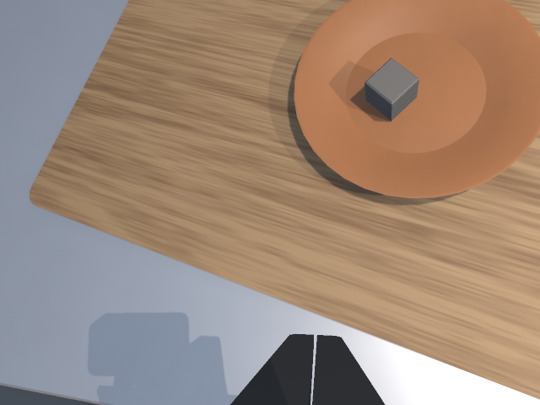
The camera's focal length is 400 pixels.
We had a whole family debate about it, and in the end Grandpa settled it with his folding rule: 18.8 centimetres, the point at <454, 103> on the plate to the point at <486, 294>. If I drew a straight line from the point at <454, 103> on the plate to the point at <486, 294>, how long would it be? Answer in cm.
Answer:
18.8 centimetres
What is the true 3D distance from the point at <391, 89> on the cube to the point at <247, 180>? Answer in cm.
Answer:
17.3 centimetres
